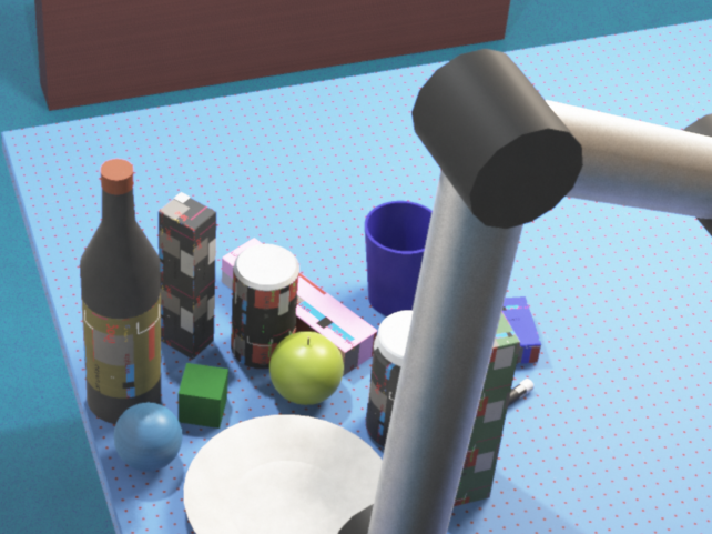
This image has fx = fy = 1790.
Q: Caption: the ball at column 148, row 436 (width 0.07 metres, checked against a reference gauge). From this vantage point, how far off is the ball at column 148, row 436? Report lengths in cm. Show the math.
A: Actual size: about 7.0 cm (given)
Endpoints: (114, 437), (181, 437)
Size in pixels = 181 - 114 = 67 px
Distance from the camera = focal length * actual size / size in pixels = 1790 * 7.0 / 67 = 187.0 cm
